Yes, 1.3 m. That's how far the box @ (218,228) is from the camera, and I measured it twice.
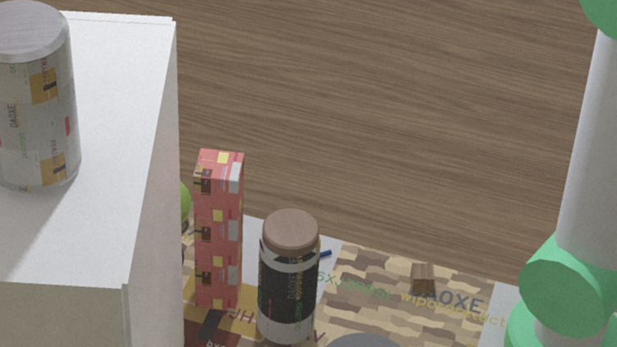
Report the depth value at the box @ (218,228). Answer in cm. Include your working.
Depth ≈ 130.0 cm (given)
No estimate is needed, so the answer is 130.0 cm.
